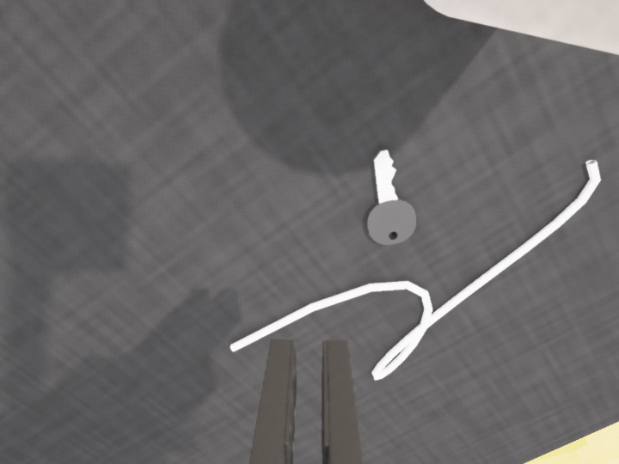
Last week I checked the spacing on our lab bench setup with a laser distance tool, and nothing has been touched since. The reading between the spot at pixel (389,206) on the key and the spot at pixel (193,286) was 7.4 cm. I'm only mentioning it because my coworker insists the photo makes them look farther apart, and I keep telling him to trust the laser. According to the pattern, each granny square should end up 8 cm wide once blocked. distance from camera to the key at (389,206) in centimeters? The key at (389,206) is at a depth of 13.2 cm.
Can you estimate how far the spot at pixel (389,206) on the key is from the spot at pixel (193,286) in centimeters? The segment joining the spot at pixel (389,206) on the key and the spot at pixel (193,286) has a length of 7.4 cm.
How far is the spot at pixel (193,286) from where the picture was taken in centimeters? The spot at pixel (193,286) is at a depth of 14.4 cm.
